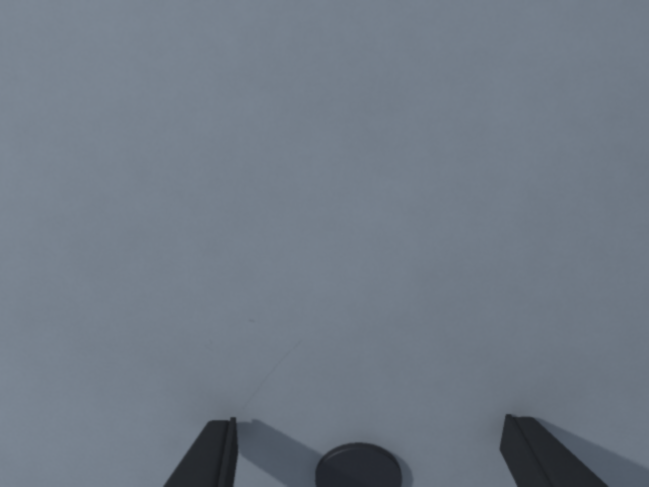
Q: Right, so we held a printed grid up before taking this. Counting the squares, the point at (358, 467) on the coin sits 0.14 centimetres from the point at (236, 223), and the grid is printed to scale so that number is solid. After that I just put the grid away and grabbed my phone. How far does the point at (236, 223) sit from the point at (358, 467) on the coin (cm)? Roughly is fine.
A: Roughly 6 centimetres. The 0.14 centimetres figure must have the wrong number or unit.
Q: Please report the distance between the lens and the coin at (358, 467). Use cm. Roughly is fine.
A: Roughly 12 centimetres.
